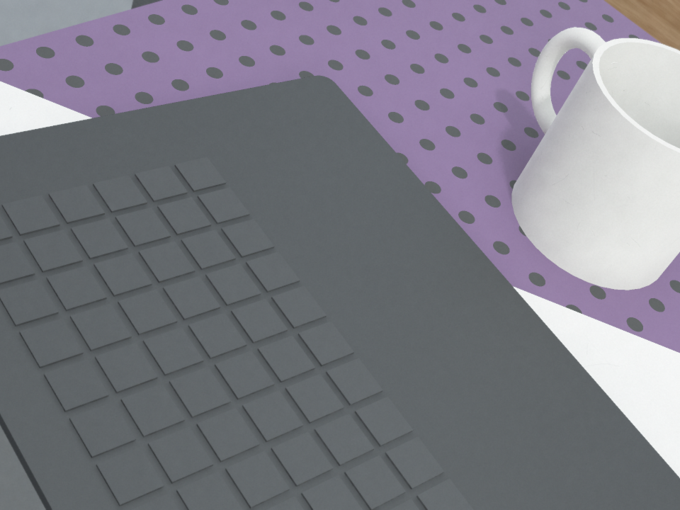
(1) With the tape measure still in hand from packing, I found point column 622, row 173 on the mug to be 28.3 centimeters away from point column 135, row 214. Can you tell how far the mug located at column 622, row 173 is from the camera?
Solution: ~62.3 centimeters.
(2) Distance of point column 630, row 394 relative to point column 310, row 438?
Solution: ~21.9 centimeters.
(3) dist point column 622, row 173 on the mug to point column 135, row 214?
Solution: 28.3 centimeters.
